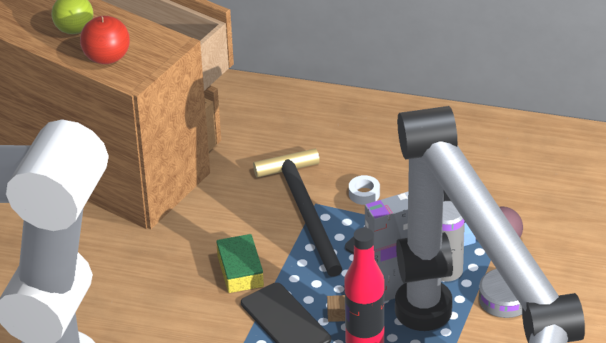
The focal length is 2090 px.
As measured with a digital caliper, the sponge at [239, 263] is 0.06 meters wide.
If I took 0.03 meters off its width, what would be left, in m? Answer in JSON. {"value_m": 0.03}
